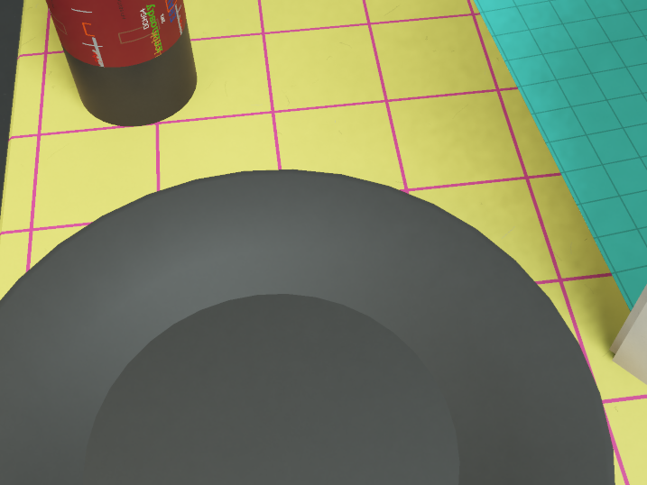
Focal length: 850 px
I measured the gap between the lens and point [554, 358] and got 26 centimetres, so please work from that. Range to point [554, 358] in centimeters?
26 centimetres.
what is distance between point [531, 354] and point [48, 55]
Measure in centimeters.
23.4 centimetres.
